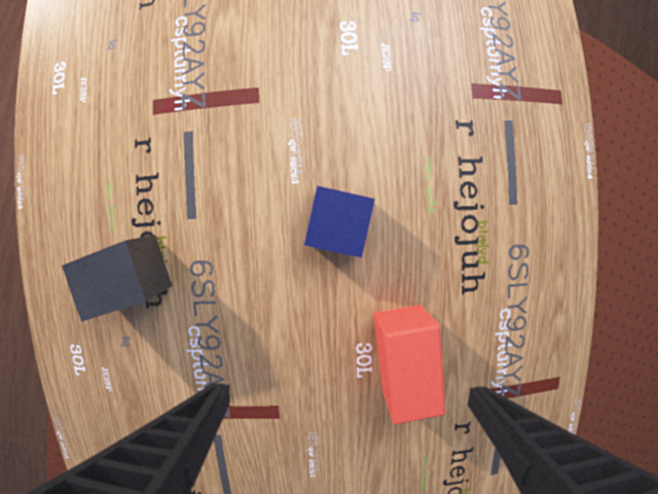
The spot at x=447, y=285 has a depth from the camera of 24 cm.
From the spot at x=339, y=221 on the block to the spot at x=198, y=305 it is 10 cm.
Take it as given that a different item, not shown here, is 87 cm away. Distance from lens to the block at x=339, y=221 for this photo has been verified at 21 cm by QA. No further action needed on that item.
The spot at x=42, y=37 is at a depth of 22 cm.
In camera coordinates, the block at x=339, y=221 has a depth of 21 cm.
